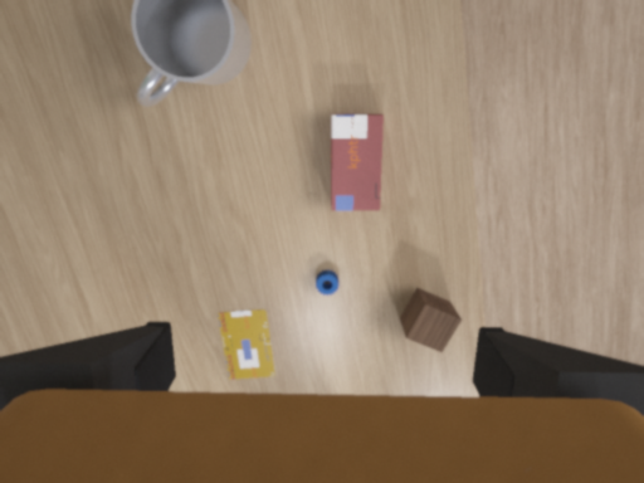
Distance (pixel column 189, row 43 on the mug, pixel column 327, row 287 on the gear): 10 inches
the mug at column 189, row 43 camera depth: 15 inches
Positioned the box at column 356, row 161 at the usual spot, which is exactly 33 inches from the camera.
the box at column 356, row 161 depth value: 33 inches
